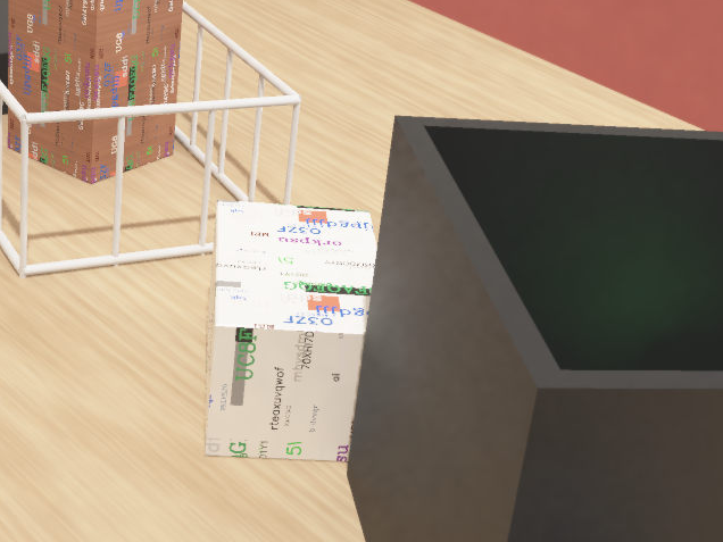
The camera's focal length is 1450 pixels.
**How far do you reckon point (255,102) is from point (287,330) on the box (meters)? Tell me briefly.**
Estimated: 0.207 meters.

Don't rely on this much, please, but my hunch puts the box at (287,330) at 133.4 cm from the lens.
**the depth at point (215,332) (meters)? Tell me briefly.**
It's 0.615 meters away.

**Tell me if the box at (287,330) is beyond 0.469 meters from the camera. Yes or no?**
Yes

